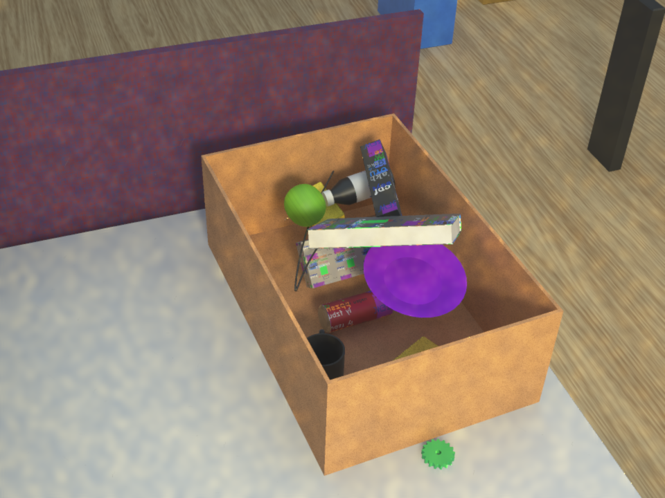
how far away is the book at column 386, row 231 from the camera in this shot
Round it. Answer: 1.5 m
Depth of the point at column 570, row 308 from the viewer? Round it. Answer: 2.7 m
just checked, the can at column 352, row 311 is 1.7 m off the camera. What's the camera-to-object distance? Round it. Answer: 1.7 m
